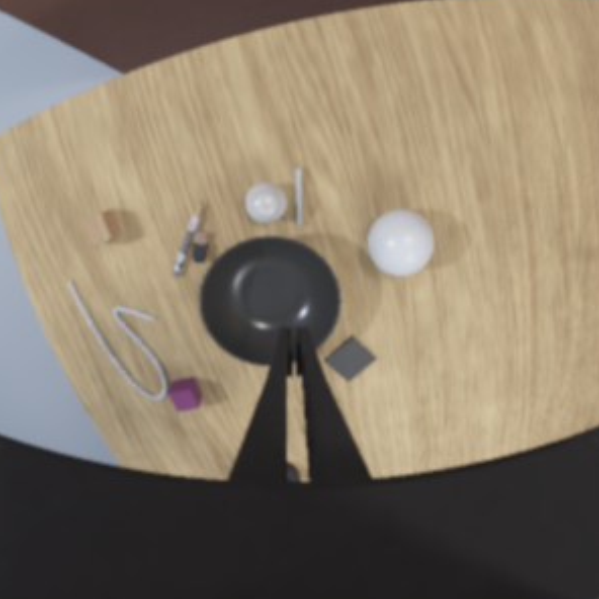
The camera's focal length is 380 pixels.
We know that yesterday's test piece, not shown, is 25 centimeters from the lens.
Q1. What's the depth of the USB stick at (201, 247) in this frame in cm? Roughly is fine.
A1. 38 centimeters.

